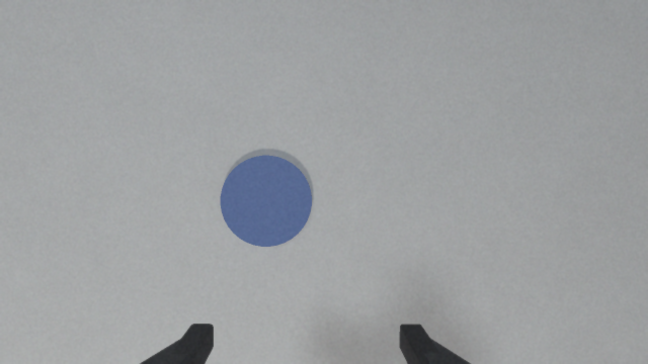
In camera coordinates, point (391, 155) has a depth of 0.409 meters.
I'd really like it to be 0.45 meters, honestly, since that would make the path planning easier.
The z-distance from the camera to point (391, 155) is 0.409 meters.
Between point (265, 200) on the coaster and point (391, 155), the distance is 0.139 meters.
